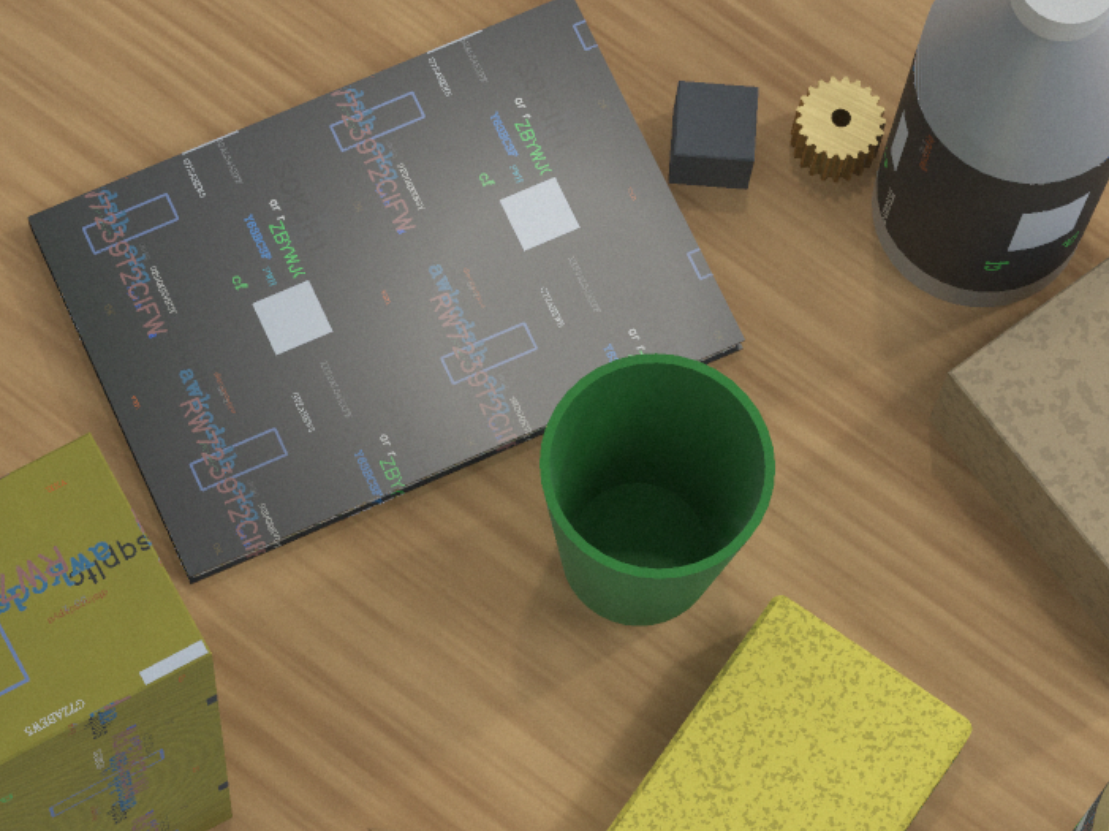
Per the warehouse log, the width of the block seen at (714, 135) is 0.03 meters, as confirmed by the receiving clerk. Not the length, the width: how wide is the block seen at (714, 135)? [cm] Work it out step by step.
Physical size ≈ 3.0 cm (as stated)
There's nothing to calculate: the width is 3.0 cm.
